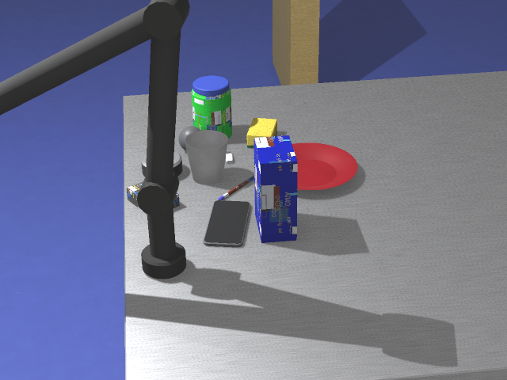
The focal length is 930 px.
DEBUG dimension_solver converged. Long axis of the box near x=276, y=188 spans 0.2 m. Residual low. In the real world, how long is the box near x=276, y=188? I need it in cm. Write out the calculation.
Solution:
Actual size = 20.0 cm (from the question)
No estimate is needed, so the answer is 20.0 cm.
